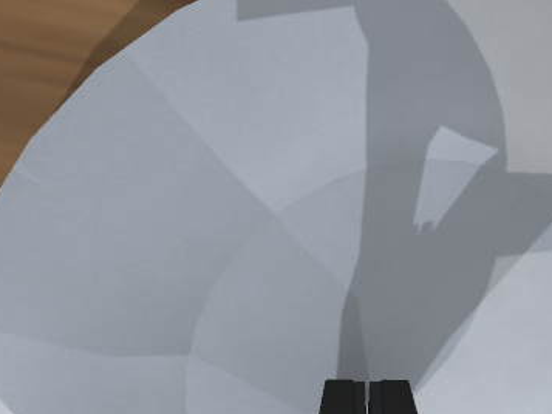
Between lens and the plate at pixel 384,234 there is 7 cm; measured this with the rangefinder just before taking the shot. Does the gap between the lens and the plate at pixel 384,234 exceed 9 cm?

No.

